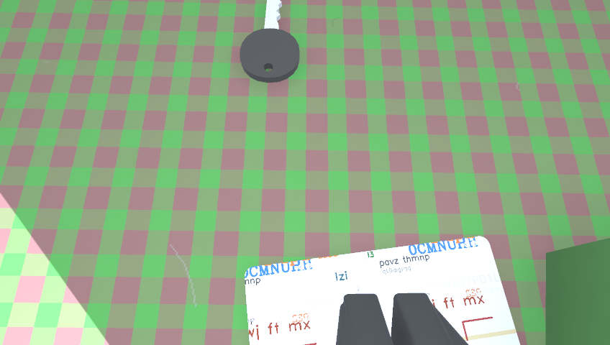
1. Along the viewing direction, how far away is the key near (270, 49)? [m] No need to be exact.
~0.16 m
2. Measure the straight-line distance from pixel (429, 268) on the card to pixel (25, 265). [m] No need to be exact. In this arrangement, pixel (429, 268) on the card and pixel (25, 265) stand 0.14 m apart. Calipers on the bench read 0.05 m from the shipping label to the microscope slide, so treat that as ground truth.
0.14 m
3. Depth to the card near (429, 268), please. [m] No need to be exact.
~0.13 m
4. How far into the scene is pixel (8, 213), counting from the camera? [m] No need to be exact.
~0.14 m
